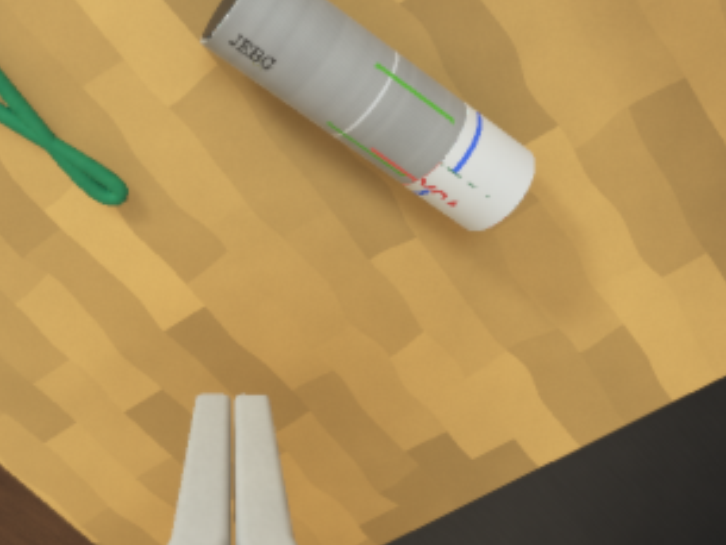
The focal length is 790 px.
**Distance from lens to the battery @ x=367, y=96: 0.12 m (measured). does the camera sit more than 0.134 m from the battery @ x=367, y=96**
No

